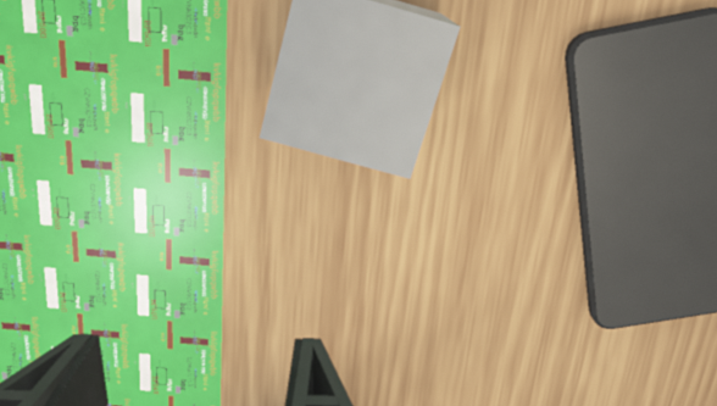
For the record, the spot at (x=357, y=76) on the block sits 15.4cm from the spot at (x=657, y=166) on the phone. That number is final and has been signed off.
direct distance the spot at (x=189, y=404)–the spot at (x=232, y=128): 101.6cm.
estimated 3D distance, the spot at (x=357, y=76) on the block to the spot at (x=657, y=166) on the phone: 15.4cm.
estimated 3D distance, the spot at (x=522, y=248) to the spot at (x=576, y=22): 11cm.
